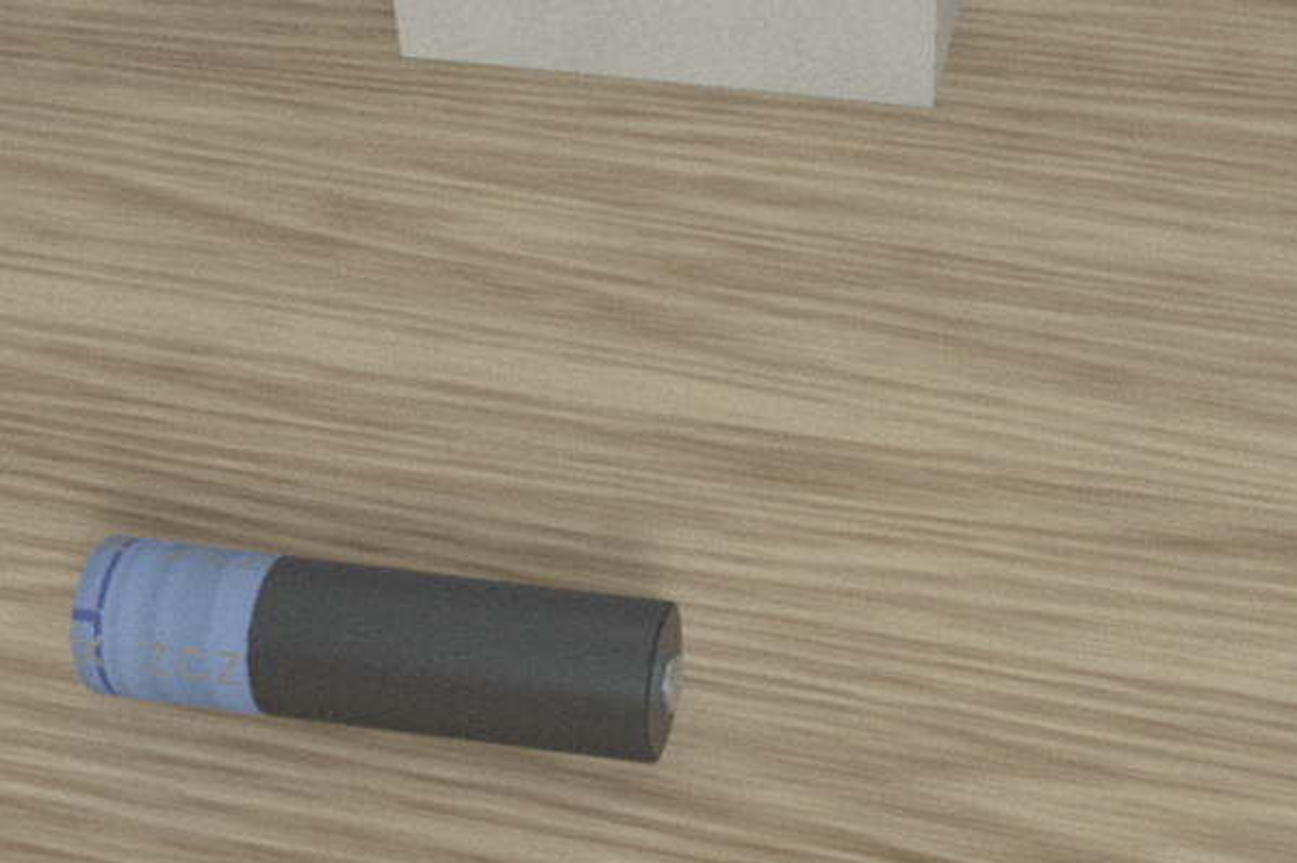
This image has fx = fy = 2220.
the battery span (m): 0.067
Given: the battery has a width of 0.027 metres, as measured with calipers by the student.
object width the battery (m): 0.027
